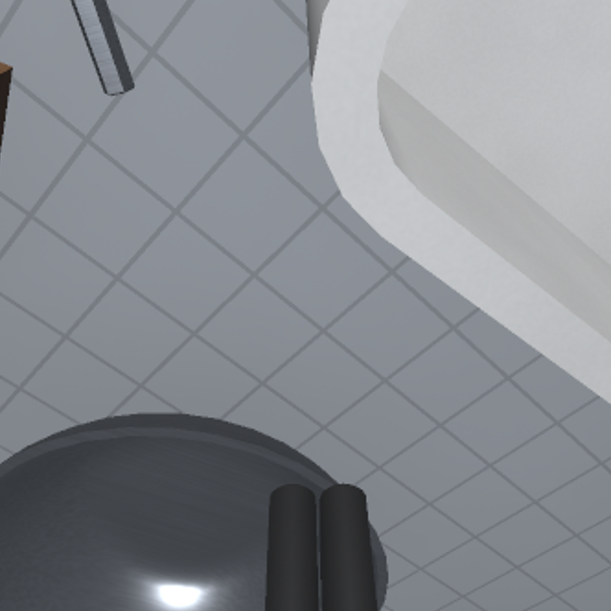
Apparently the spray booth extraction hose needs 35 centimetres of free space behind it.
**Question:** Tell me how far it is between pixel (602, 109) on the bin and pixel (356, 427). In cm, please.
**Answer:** Around 11.1 centimetres.

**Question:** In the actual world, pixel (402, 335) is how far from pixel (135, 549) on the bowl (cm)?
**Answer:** Around 12.8 centimetres.

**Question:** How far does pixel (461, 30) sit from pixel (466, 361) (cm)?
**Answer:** Around 9 centimetres.

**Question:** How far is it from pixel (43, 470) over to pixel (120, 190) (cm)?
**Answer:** Around 9.1 centimetres.

